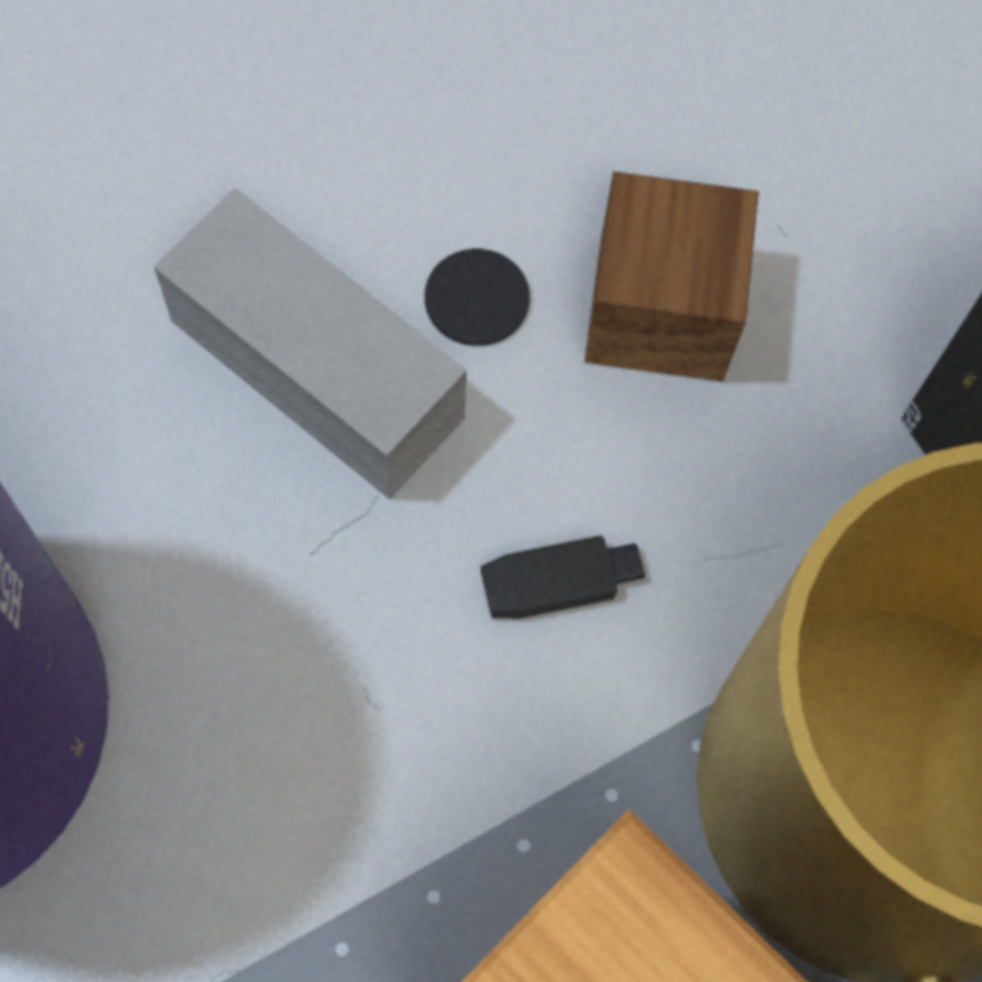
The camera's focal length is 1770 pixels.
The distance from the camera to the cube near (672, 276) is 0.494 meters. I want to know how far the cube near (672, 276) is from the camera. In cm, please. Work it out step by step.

Depth ≈ 49.4 cm (as stated)
Answer: 49.4 cm
